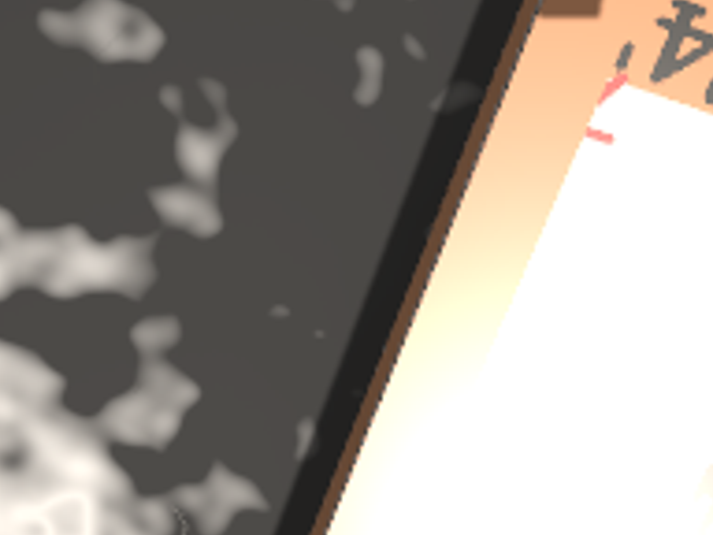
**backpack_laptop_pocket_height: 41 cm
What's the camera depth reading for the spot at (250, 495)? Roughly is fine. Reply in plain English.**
The range from the camera to the spot at (250, 495) is 26 cm.

